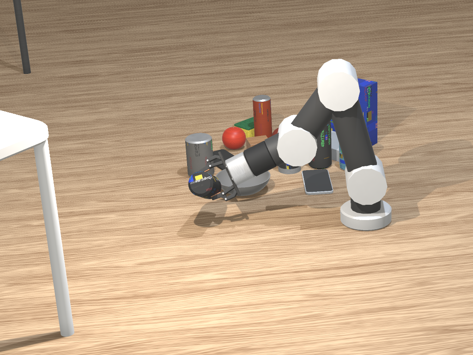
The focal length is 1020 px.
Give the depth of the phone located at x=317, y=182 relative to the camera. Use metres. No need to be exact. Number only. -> 2.7
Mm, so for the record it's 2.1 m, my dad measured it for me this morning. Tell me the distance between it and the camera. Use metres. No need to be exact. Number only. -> 2.1
